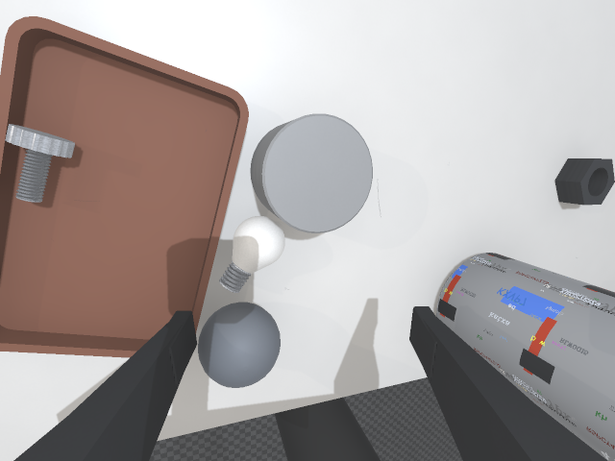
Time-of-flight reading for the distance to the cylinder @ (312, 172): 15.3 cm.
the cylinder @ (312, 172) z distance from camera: 15.3 cm
